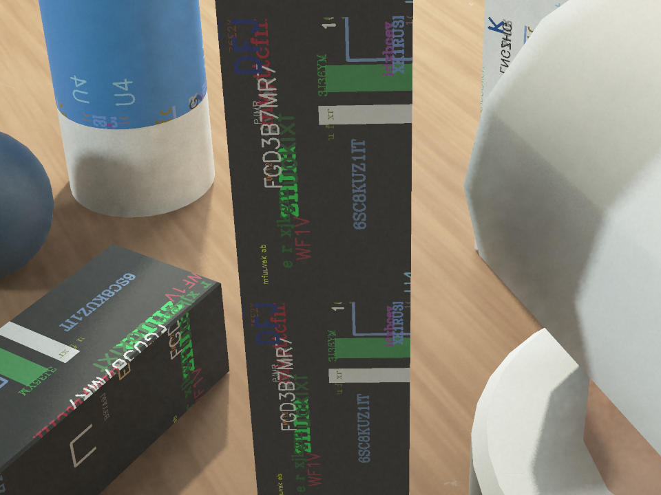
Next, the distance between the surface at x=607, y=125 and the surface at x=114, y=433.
17.5 cm.
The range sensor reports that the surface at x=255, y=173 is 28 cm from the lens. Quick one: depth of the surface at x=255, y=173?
28 cm.
